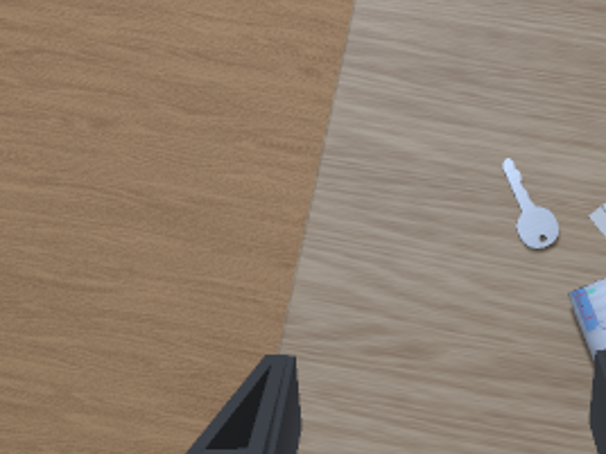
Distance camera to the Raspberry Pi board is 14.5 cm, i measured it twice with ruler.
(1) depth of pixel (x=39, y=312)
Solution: 133.8 cm
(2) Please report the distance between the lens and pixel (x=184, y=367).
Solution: 128.7 cm
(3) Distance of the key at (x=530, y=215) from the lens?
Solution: 38.4 cm
